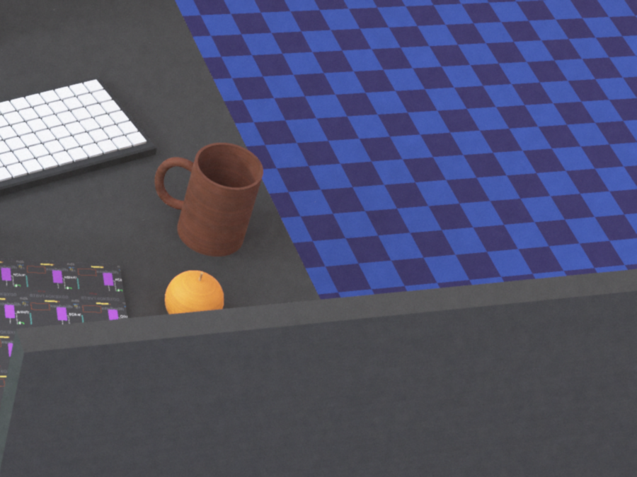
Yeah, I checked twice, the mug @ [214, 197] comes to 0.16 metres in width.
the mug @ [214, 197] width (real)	0.16 metres
